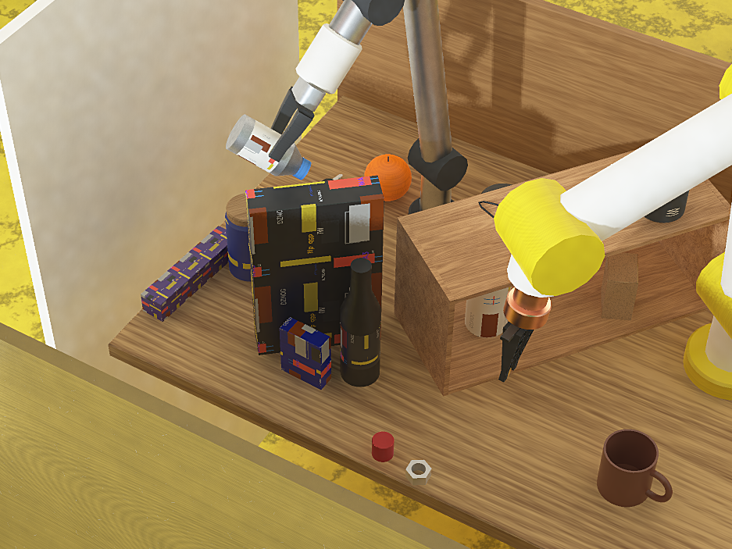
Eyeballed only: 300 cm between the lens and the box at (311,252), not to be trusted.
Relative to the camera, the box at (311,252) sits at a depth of 219 cm.
